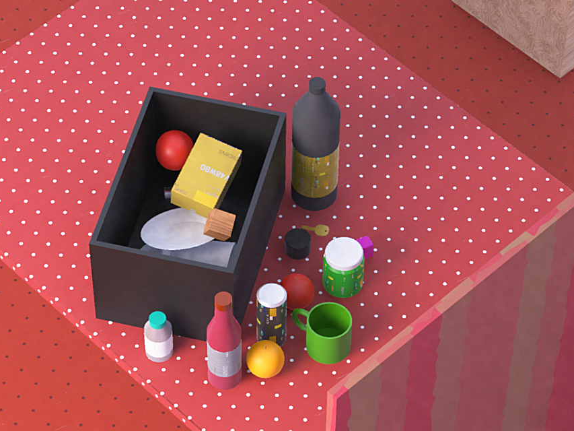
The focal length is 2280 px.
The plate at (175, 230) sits 4.17 meters from the camera.
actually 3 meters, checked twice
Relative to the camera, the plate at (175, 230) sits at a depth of 3 meters.
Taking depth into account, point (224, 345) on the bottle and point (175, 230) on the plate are 0.22 meters apart.
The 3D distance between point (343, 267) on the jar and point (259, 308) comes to 0.13 meters.
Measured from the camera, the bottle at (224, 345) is 2.84 meters away.
